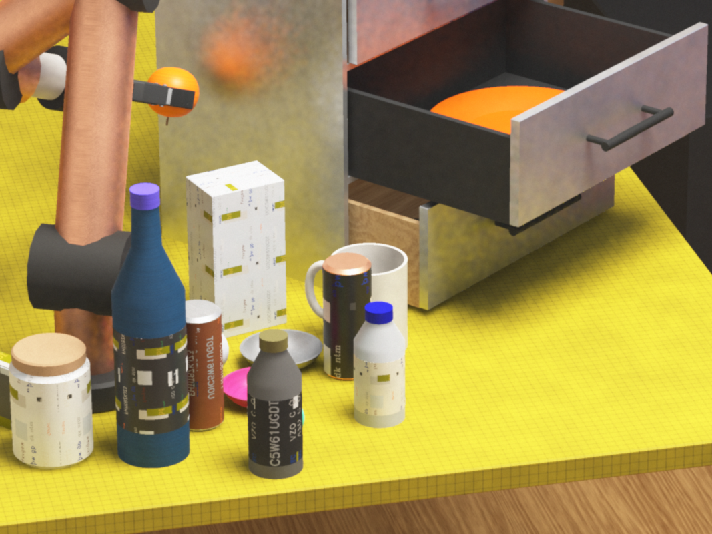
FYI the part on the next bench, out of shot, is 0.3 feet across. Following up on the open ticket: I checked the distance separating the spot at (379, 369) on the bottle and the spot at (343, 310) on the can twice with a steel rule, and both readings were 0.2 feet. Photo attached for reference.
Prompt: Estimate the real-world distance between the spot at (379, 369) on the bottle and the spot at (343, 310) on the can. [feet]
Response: 0.2

